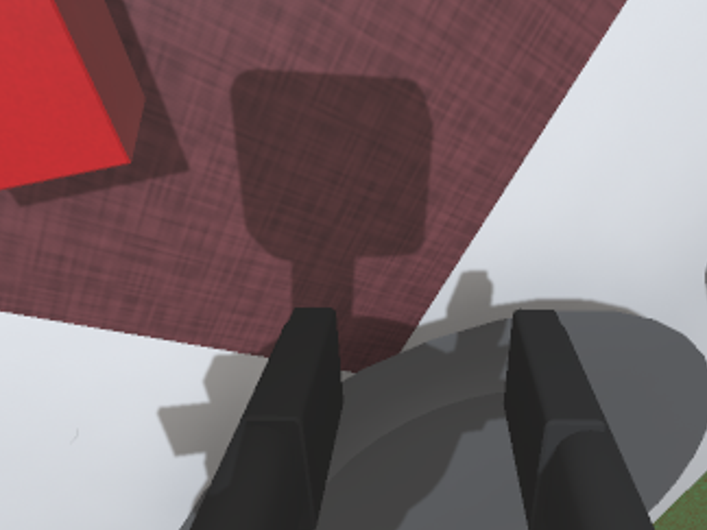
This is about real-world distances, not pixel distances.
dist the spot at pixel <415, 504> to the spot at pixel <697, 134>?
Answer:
Straight line: 0.19 m.
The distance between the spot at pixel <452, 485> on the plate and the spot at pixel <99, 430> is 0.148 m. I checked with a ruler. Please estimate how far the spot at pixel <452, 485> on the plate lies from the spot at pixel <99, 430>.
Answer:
0.148 m
